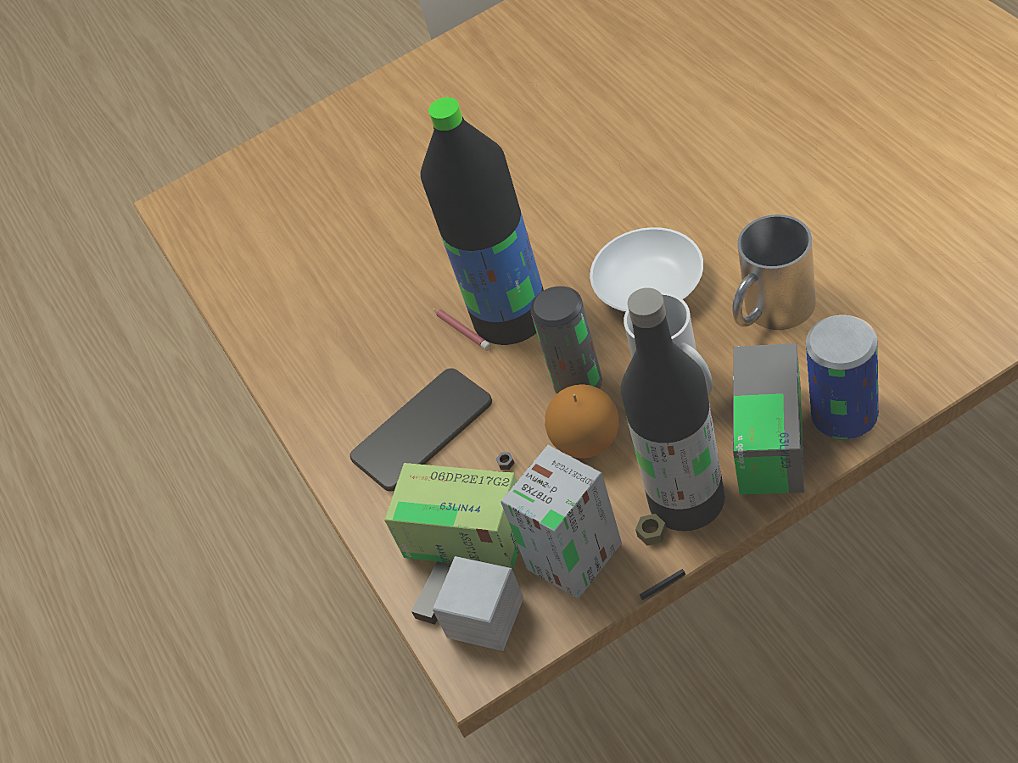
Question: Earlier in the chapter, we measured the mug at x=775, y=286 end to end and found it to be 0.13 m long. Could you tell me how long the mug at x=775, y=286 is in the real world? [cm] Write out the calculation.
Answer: Physical size ≈ 13.0 cm (from the question)
Answer: 13.0 cm
